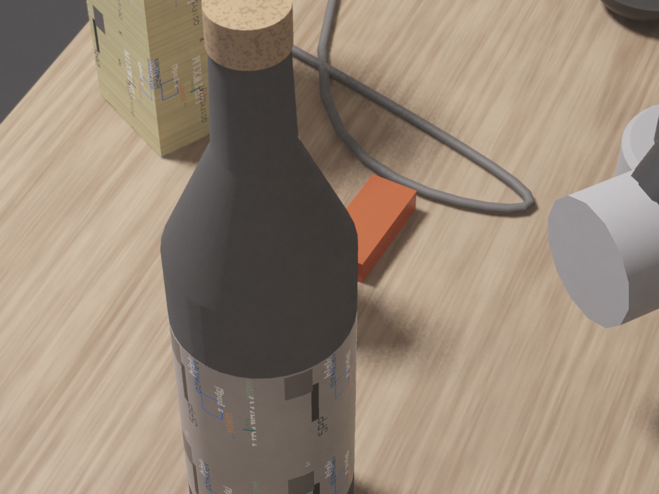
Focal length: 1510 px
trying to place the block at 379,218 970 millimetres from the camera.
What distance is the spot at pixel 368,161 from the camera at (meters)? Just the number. 0.874
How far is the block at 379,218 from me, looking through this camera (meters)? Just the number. 0.829
